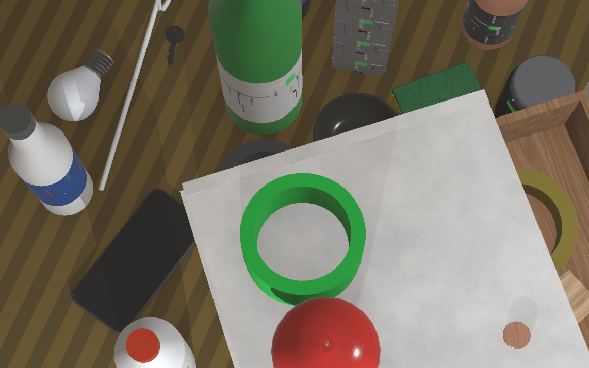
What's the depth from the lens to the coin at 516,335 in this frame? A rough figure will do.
It's about 0.9 m away.
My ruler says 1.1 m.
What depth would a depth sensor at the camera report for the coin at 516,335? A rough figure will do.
Depth: 1.1 m.
